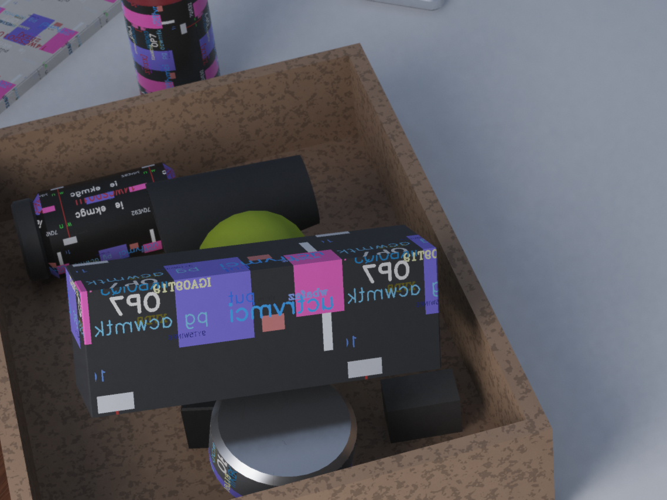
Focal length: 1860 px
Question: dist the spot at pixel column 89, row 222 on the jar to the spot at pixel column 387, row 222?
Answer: 207 mm

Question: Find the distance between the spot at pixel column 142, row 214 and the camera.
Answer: 1252 mm

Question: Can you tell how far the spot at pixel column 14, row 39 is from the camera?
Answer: 1499 mm

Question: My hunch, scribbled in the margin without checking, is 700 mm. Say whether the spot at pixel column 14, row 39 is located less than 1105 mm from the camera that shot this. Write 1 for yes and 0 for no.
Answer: 0

